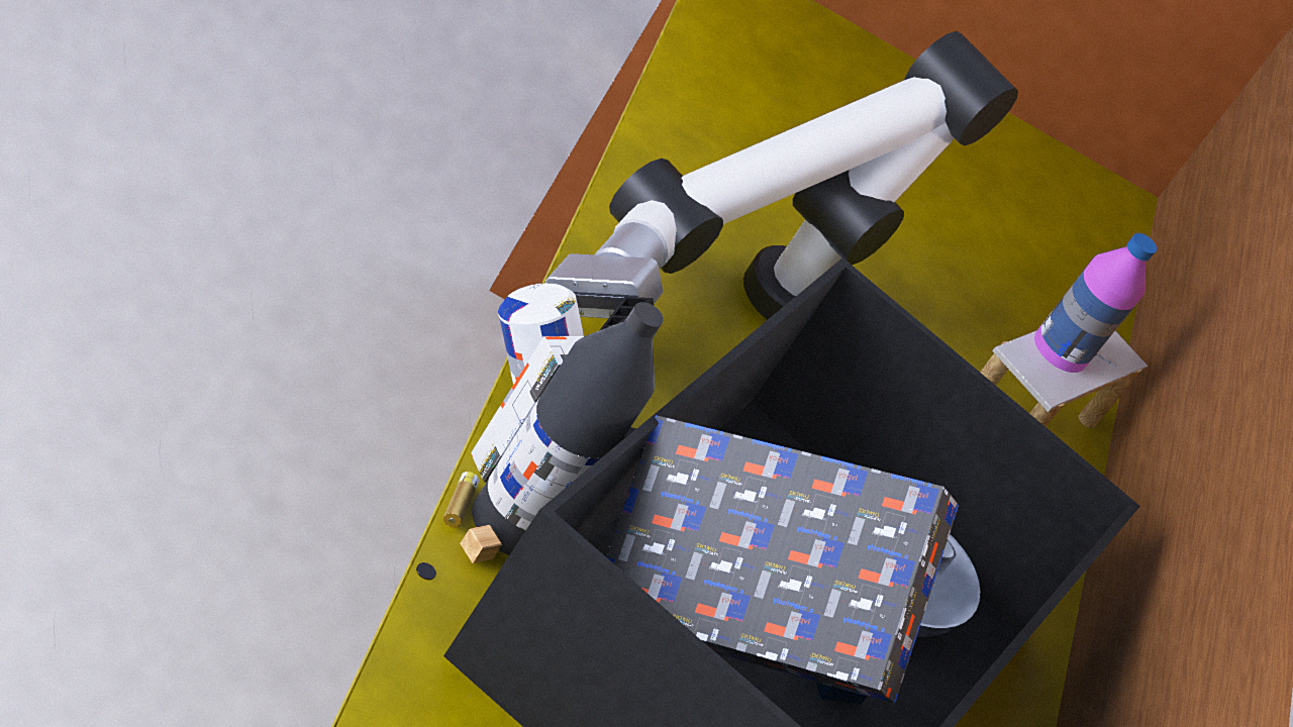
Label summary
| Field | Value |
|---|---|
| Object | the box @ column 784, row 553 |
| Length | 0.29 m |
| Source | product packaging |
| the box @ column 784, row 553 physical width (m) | 0.19 |
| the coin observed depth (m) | 2.73 |
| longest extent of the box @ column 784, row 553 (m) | 0.29 |
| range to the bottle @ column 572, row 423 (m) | 2.68 |
